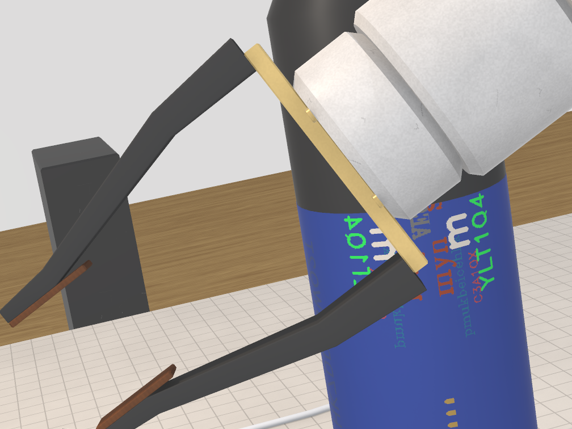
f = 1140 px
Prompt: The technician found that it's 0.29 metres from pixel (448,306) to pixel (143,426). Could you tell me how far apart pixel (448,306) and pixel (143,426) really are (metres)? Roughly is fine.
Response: It comes to 0.29 metres.

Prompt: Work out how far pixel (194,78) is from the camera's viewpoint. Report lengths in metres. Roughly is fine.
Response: That's 0.36 metres.

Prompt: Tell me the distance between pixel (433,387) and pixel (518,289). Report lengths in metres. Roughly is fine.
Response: I get 0.06 metres.

